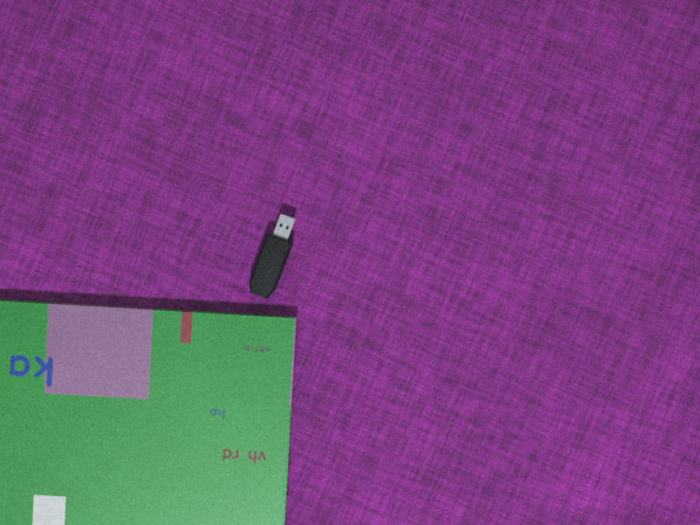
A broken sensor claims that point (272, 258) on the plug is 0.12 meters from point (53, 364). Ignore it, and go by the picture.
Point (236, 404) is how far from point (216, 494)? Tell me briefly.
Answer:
From point (216, 494) to point (236, 404) it is 0.048 meters.
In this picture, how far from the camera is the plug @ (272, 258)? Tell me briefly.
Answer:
The range from the camera to the plug @ (272, 258) is 0.871 meters.
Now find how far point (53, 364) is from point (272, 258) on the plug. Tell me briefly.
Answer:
The 3D distance between point (272, 258) on the plug and point (53, 364) comes to 0.126 meters.
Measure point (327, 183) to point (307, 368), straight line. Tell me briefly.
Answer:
Measured point to point, point (327, 183) and point (307, 368) are 0.097 meters apart.
